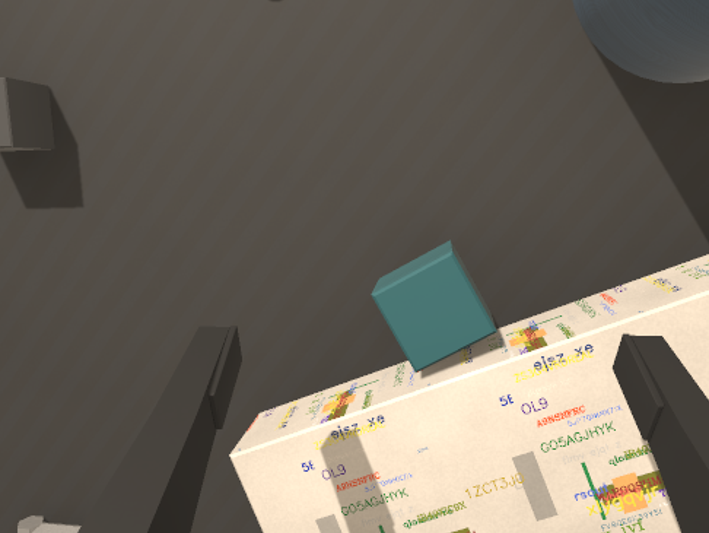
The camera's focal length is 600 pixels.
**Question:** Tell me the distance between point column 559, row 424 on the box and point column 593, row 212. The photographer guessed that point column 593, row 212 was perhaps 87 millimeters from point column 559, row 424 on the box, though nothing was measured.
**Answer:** Around 67 millimeters.

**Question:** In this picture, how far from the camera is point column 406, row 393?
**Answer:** That's 172 millimeters.

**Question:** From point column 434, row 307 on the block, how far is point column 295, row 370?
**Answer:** I get 62 millimeters.

